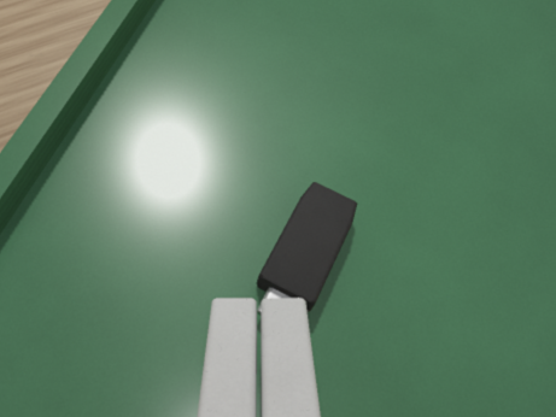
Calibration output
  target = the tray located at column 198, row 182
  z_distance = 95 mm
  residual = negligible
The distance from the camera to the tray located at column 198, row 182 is 95 mm.
